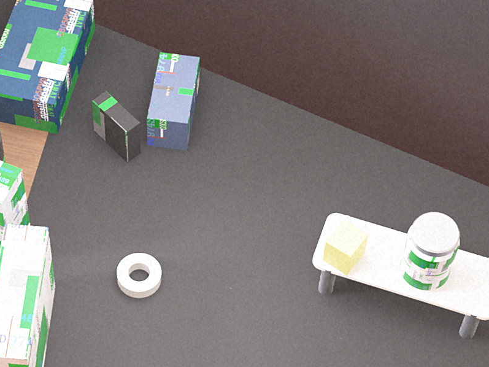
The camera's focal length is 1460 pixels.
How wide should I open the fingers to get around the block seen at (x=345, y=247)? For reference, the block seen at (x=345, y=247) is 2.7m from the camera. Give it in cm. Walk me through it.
Distance = 270.0 cm (from the question)
Endpoints: (329, 237), (361, 256)
Apparent size = √((361 − 329)² + (256 − 237)²) = 37 px
True size = distance × apparent size / focal length = 270.0 × 37 / 1460 = 6.8 cm
